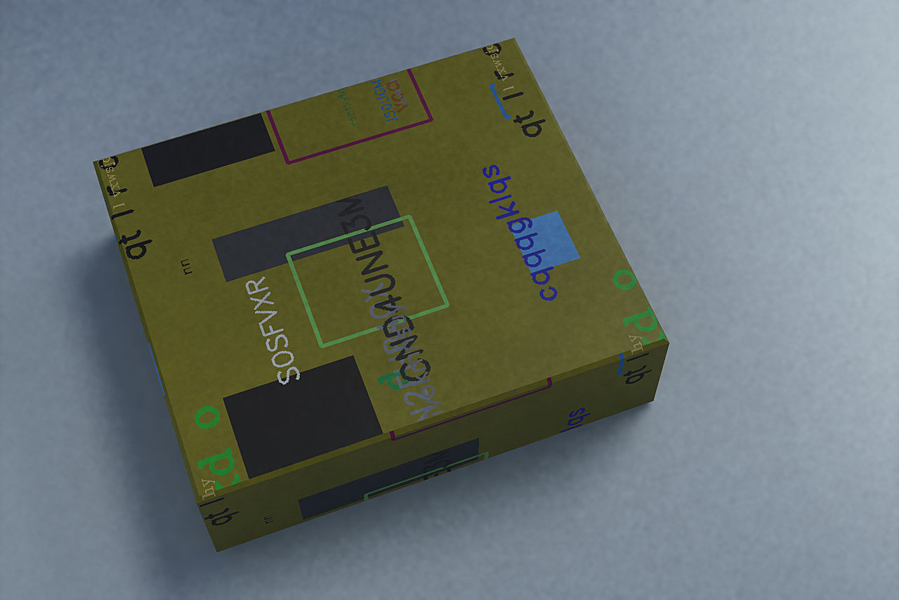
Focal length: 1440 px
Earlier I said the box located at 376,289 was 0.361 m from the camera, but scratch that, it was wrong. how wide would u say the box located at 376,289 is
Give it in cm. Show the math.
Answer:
Distance ≈ 26.2 cm
Endpoints: (152, 357), (601, 208)
Size in the image = sqrt((601 - 152)^2 + (357 - 208)^2) = 473 px
Physical size = distance * size in the image / focal length = 26.2 * 473 / 1440 = 8.6 cm
